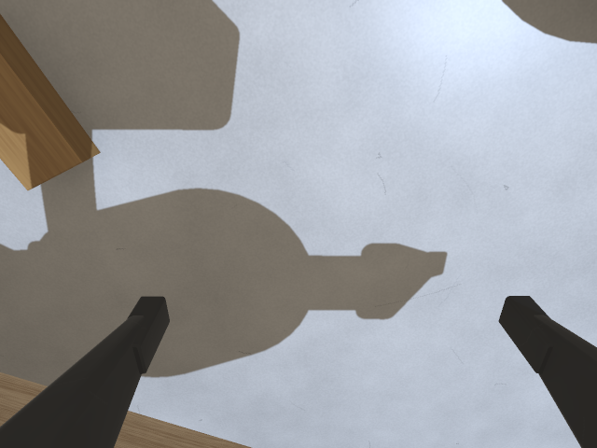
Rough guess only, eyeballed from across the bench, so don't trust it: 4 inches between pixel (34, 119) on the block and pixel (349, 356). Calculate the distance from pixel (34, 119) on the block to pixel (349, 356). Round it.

Roughly 5 inches.

